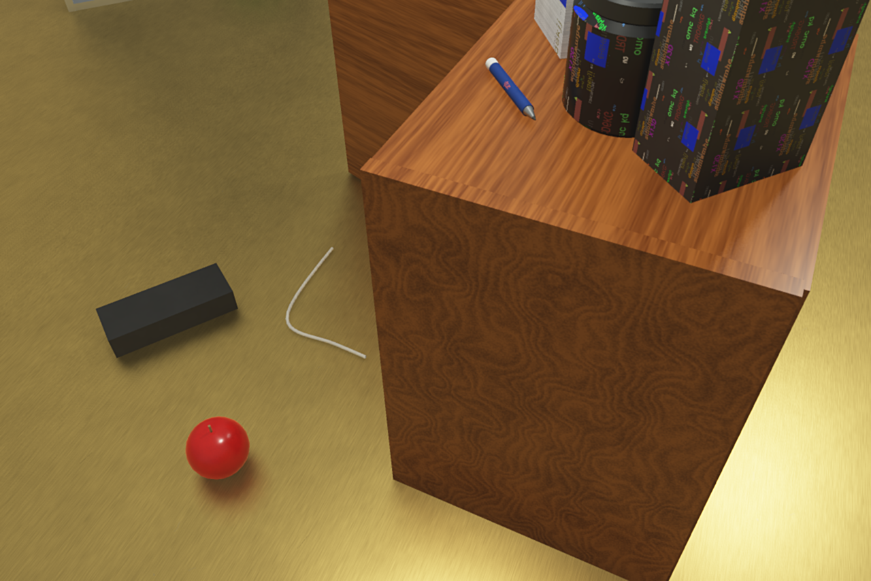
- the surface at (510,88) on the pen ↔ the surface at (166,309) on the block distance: 565 mm
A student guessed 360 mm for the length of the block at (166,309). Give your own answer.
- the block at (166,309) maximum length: 155 mm
